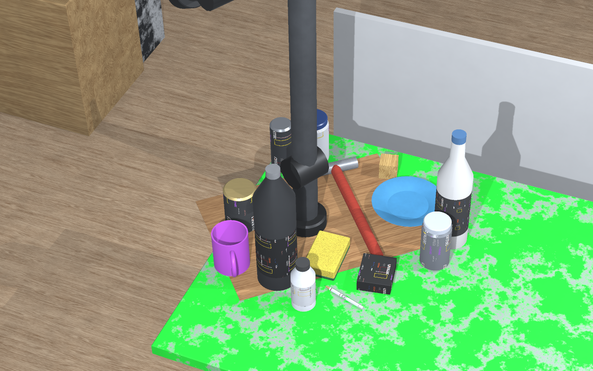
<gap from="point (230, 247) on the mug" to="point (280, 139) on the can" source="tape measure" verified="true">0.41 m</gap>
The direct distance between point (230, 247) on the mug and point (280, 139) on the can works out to 0.41 m.
